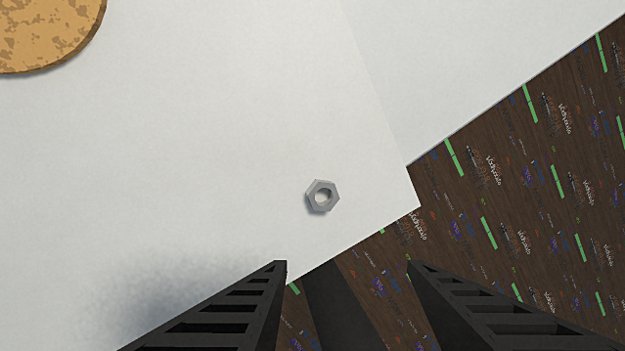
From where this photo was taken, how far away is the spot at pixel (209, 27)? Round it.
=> About 0.12 m.
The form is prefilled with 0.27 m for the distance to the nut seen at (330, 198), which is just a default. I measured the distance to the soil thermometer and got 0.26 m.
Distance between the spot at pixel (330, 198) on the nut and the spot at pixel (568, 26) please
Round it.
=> About 0.19 m.
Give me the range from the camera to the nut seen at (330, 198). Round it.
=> About 0.14 m.
